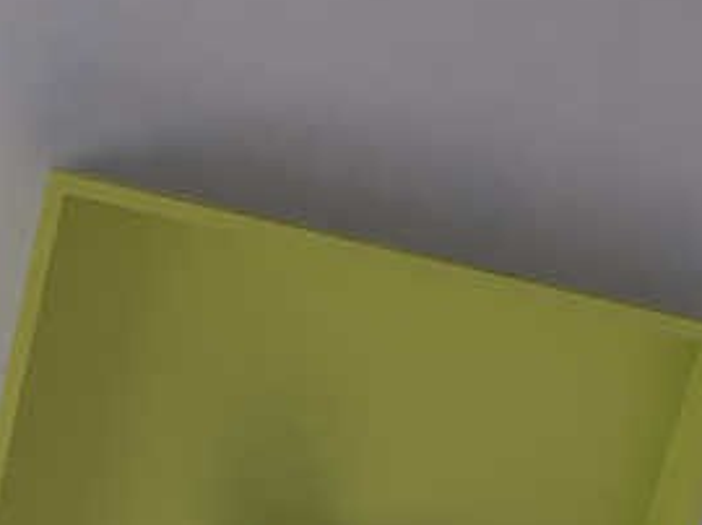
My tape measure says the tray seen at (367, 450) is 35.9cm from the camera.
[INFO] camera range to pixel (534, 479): 36.8cm
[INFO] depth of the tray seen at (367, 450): 35.9cm
